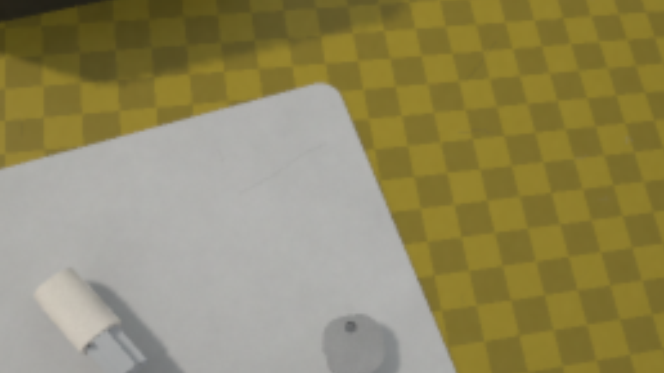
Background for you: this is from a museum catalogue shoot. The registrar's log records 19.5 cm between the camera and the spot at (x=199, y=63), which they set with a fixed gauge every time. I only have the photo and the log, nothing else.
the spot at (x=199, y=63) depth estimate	19.5 cm
